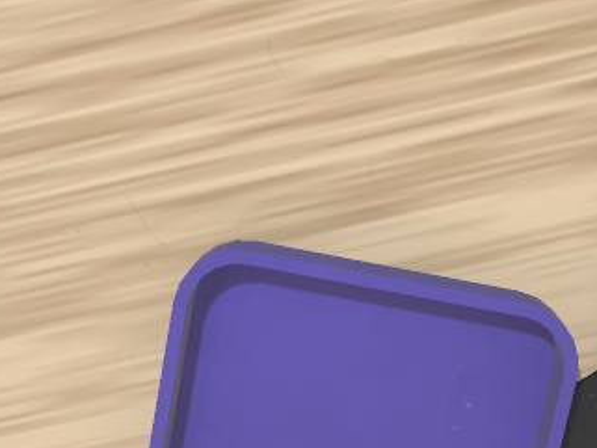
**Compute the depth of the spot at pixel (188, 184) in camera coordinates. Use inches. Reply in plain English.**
Somewhere near 13.5 inches.

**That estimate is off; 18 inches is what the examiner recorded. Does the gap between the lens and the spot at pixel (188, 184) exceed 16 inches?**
Yes

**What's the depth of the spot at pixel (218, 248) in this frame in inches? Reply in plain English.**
The depth is 17.6 inches.

